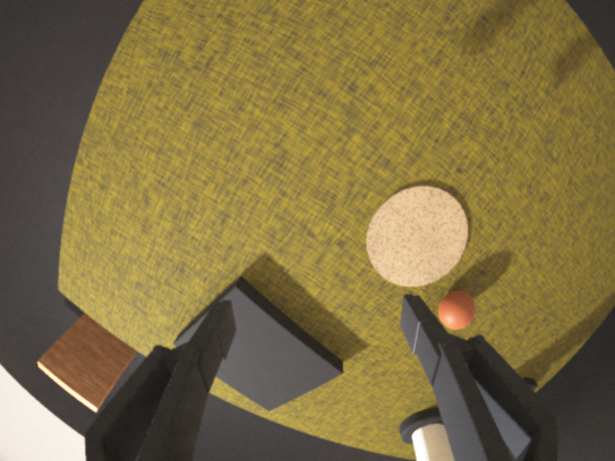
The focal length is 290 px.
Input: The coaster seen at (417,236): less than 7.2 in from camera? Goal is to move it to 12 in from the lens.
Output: nope
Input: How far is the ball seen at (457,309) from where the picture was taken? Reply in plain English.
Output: Roughly 9.5 in from the viewpoint.
